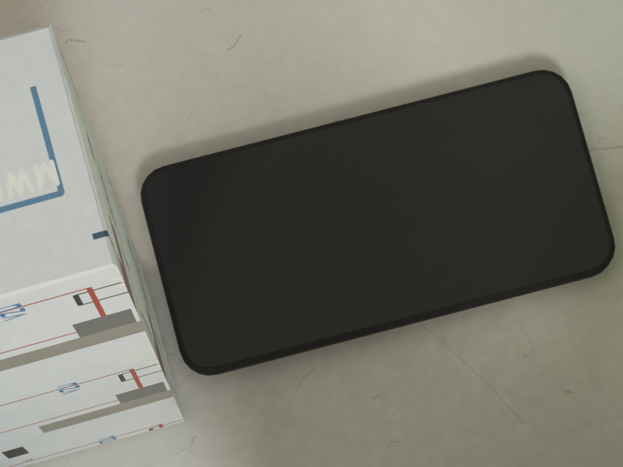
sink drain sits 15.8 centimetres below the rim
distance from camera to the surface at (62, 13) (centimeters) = 90.9
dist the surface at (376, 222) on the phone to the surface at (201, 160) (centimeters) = 6.3
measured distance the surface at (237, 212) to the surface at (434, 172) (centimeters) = 6.8
